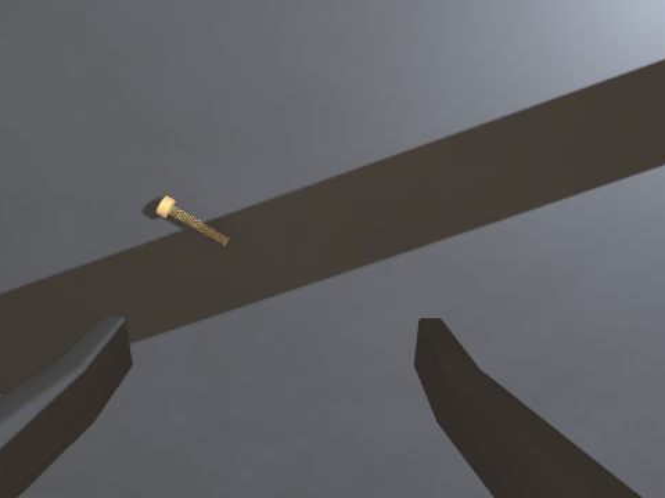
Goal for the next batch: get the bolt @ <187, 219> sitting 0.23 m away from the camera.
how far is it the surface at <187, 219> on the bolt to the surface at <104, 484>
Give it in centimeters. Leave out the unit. 20.7
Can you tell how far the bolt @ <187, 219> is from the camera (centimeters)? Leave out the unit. 18.6
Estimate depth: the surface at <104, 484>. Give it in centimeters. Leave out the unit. 26.3
